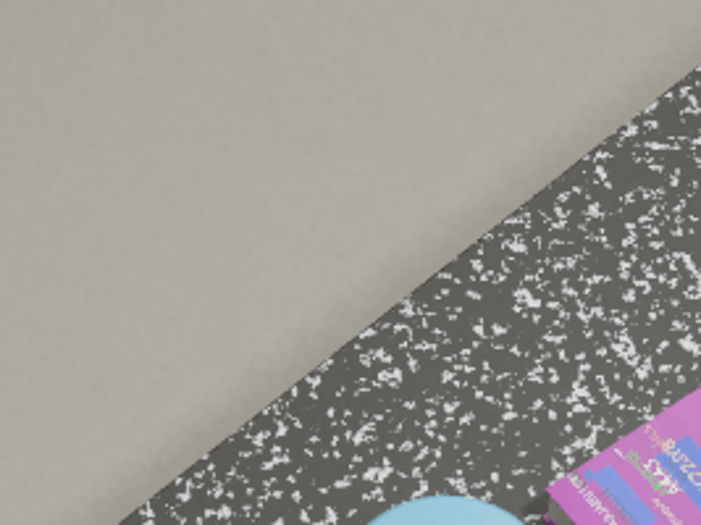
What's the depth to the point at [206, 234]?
204.8cm.
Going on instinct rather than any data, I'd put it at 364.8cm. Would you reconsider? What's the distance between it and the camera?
204.8cm.
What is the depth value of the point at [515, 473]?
98.7cm.
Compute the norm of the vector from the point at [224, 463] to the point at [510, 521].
20cm.
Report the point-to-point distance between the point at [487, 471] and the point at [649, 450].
7.2cm.
